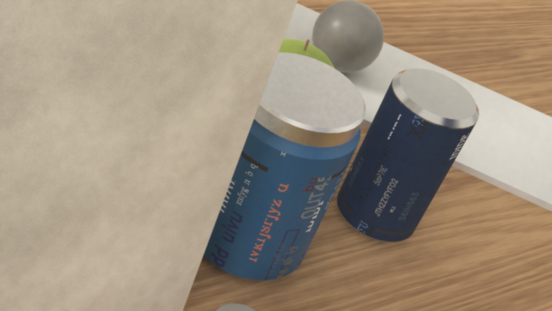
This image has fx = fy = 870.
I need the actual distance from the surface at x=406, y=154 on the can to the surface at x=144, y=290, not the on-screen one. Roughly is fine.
about 22 cm
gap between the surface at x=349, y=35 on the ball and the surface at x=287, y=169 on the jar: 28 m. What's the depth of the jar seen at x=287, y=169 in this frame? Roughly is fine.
about 52 cm
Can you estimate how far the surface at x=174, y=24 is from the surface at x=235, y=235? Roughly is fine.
about 24 cm
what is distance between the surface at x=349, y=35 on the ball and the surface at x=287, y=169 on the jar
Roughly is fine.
That 28 m doesn't fit this picture. I'd estimate 28 cm.
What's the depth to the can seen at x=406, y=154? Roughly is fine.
about 60 cm
